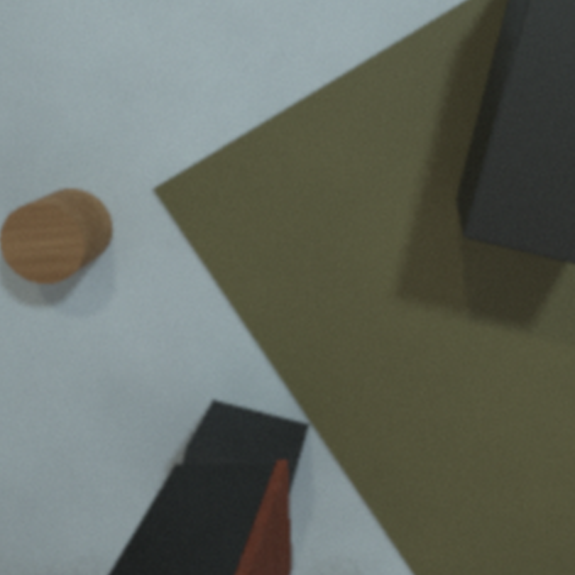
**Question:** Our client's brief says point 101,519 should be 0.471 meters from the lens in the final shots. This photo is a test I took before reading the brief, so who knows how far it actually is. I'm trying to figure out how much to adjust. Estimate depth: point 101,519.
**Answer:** Close to 0.338 meters.

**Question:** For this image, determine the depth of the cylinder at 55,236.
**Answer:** About 0.279 meters from the camera.

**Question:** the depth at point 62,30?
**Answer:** 0.285 meters.

